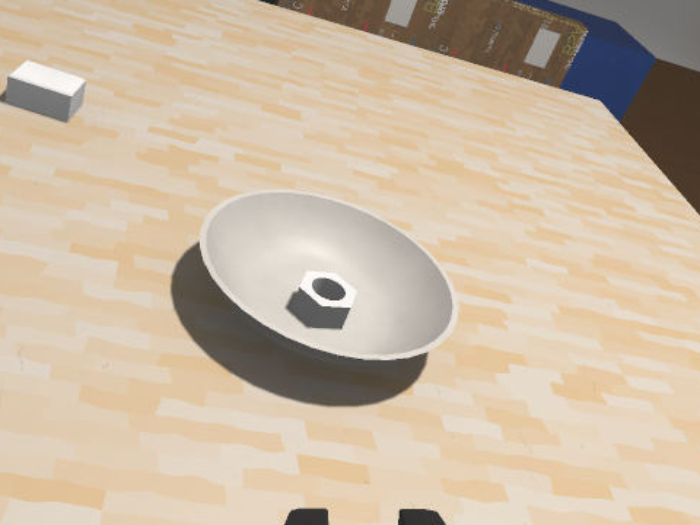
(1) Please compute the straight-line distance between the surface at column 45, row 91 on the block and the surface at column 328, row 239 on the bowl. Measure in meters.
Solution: 0.181
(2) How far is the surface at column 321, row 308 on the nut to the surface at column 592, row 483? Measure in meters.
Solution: 0.142
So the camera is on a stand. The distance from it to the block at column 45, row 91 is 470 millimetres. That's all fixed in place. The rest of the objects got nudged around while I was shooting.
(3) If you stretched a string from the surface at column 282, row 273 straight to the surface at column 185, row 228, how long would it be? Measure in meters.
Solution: 0.061
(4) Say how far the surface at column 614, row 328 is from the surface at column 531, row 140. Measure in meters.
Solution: 0.275
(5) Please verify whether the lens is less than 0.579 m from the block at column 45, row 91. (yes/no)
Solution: yes
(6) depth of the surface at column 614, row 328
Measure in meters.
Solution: 0.501
